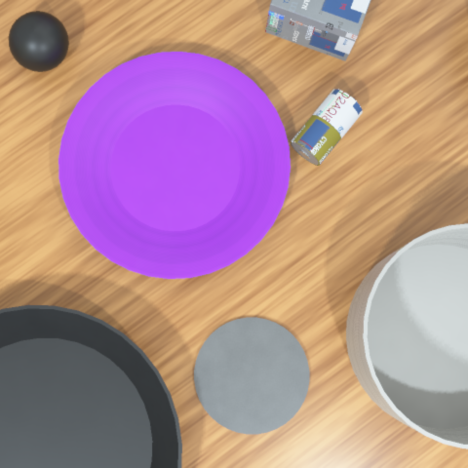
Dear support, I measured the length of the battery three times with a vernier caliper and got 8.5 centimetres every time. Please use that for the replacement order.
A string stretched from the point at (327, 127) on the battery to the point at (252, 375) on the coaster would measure 28.8 centimetres.
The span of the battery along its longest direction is 8.5 centimetres.
